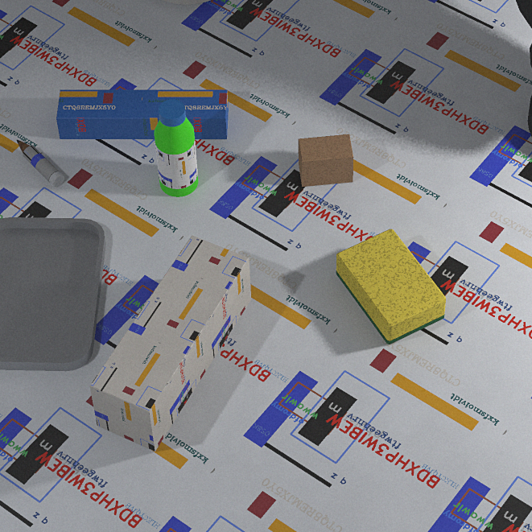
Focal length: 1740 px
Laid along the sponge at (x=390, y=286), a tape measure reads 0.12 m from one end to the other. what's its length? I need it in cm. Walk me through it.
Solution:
Physical size ≈ 12.0 cm (given)
So the length is 12.0 cm.
